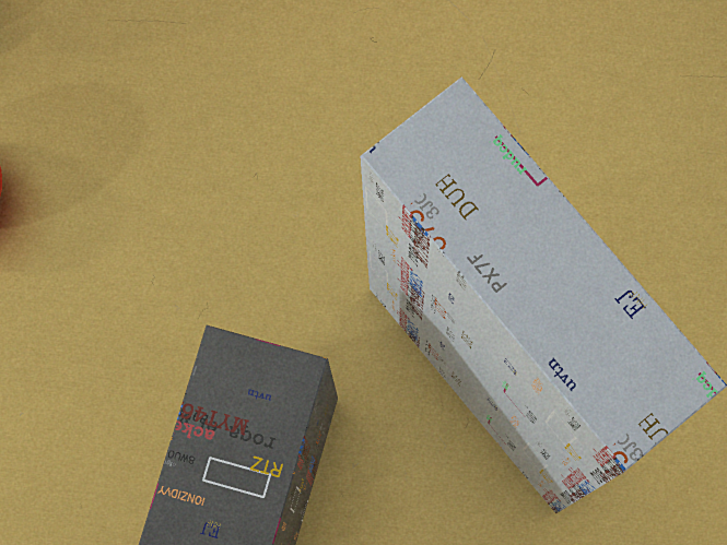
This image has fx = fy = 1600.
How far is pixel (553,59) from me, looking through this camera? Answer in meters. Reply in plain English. Relative to the camera, pixel (553,59) sits at a depth of 1.048 m.
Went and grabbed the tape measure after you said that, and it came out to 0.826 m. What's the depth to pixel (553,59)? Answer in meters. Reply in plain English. Along the camera's viewing axis, pixel (553,59) is 0.826 m out.
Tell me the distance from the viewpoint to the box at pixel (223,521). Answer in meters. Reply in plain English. The distance from the camera to the box at pixel (223,521) is 0.654 m.
